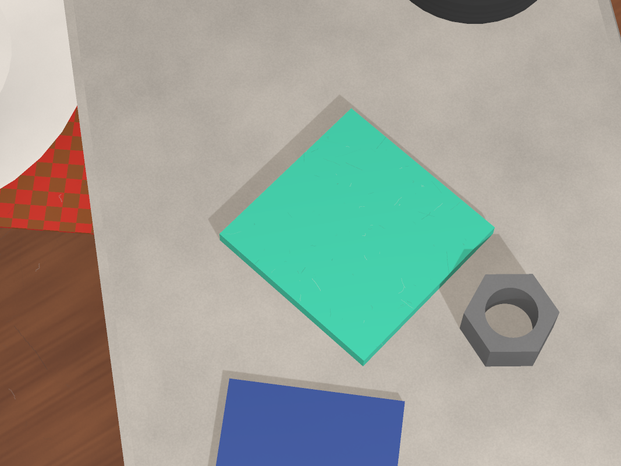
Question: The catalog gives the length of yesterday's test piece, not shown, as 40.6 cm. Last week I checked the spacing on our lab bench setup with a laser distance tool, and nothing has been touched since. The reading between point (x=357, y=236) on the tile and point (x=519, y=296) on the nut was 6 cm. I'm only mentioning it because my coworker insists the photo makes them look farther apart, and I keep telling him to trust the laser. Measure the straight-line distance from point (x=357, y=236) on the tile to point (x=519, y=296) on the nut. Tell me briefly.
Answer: I get 6 cm.

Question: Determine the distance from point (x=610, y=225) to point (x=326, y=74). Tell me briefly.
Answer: 11.7 cm

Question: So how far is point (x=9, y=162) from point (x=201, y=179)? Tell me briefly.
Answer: It comes to 26.6 cm.

